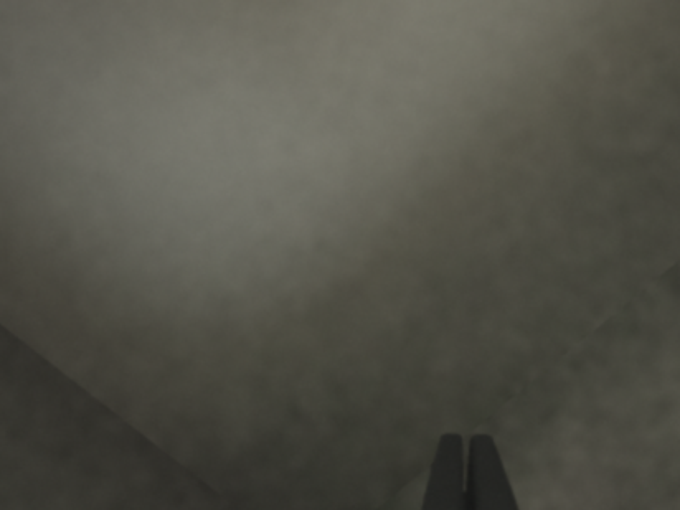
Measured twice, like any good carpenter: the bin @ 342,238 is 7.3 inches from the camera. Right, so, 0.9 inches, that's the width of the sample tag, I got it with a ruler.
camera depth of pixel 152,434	7.8 inches.
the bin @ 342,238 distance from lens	7.3 inches.
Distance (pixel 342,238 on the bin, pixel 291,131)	0.8 inches.
